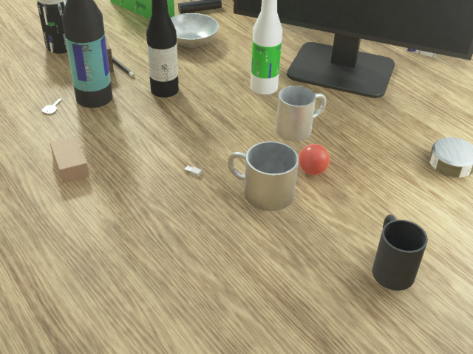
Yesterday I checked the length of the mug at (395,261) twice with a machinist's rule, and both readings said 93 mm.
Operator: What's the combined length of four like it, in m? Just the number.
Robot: 0.372
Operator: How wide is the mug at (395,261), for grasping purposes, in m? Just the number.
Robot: 0.055
